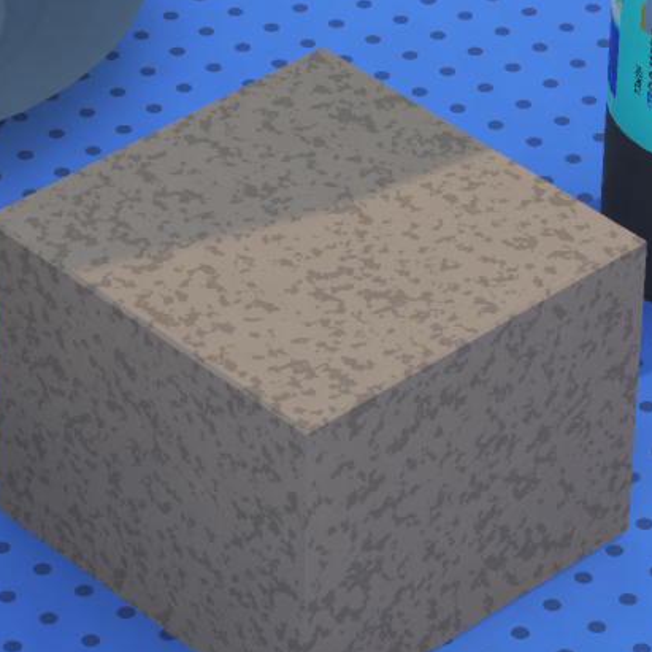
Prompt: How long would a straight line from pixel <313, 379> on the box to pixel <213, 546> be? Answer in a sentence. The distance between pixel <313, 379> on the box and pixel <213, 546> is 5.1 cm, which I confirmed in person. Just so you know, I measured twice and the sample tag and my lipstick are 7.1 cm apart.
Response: I get 5.1 cm.

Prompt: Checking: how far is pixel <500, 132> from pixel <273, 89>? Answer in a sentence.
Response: It comes to 14.1 cm.

